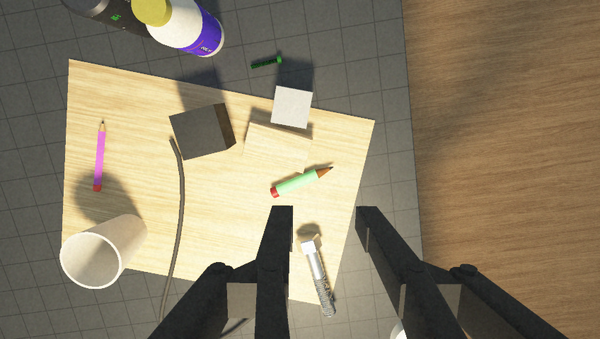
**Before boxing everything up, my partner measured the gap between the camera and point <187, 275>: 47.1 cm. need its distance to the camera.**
47.1 cm.

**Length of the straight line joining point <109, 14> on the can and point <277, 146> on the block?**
Approximately 20.6 cm.

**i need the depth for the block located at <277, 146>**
Approximately 40.2 cm.

